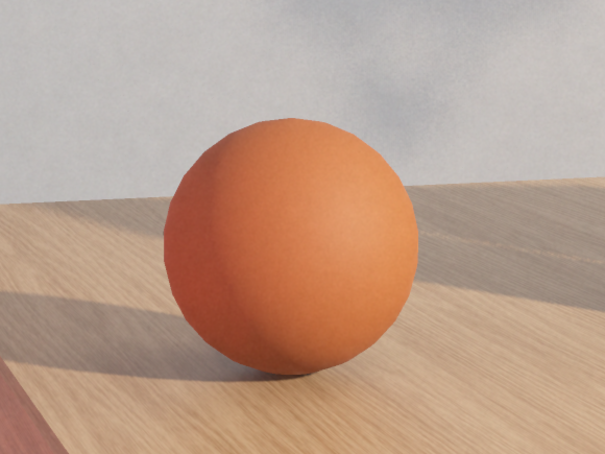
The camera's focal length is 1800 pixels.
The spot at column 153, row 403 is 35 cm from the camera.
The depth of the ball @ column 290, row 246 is 34 cm.
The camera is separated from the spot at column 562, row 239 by 53 cm.
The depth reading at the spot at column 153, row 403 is 35 cm.
